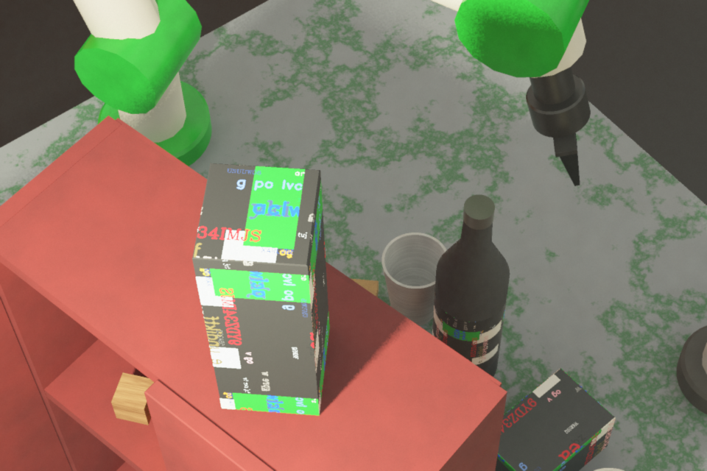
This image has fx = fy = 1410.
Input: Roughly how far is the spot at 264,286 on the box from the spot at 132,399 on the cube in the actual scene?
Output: about 42.6 cm
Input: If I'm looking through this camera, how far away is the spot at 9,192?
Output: about 175.4 cm
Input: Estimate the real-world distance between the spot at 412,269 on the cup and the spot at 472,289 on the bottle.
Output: about 21.7 cm
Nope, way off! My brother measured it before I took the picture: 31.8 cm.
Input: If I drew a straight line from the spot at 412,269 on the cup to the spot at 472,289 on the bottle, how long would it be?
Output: 31.8 cm
